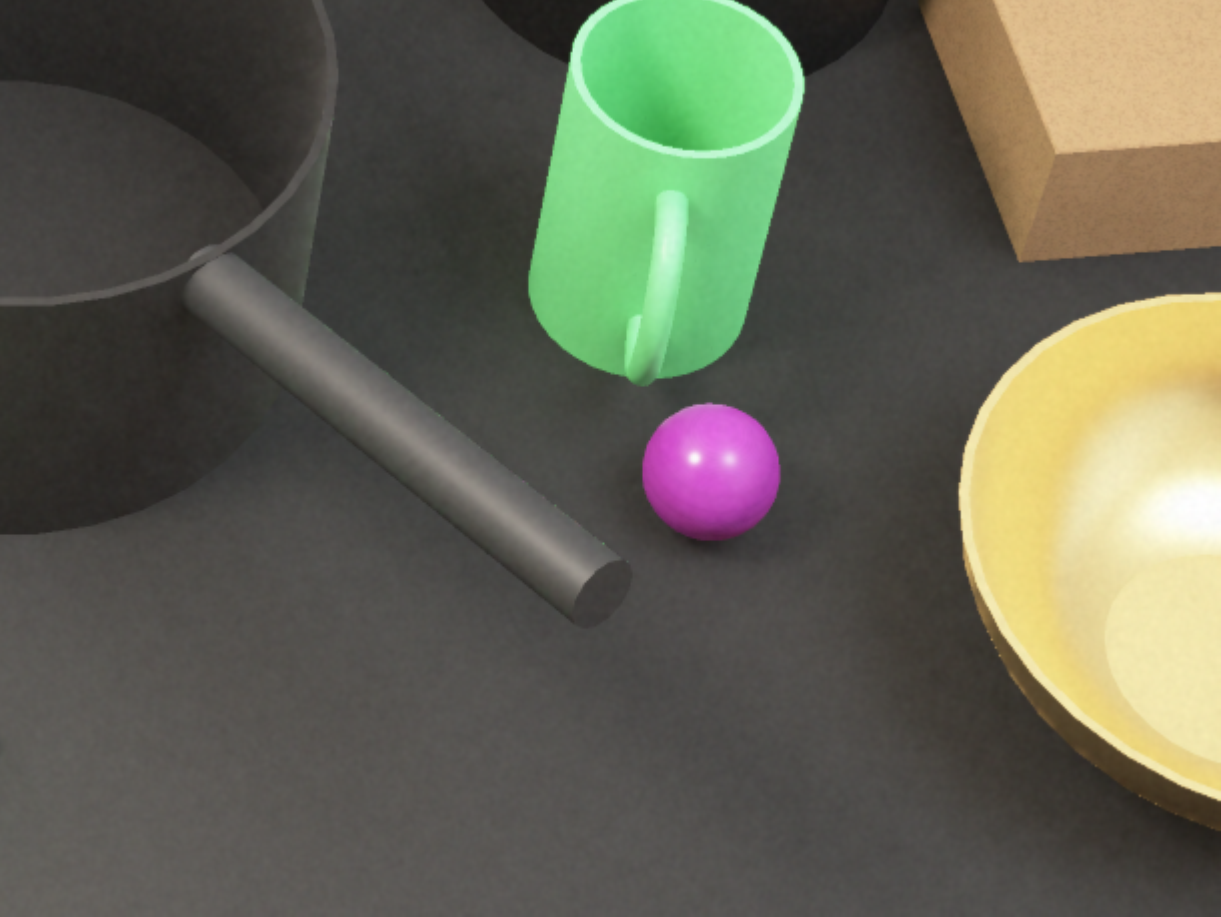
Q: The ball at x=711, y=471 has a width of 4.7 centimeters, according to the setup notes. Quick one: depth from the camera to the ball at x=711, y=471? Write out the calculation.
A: Real size ≈ 4.7 cm, as given
Edge pixels: (643, 472), (779, 472)
Apparent size = 779 - 643 = 136 px
Focal length ≈ 3700 px
Distance from the camera = focal length * real size / apparent size = 3700 * 4.7 / 136 = 127.9 cm
